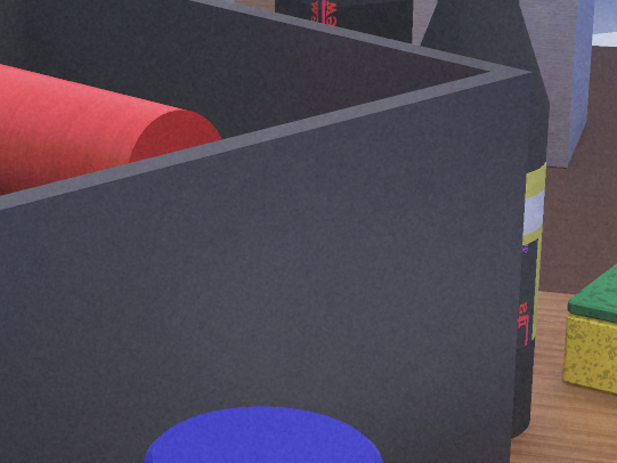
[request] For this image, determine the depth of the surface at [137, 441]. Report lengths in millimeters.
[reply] 549 mm
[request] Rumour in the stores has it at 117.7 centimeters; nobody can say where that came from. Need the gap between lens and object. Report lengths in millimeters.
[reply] 549 mm
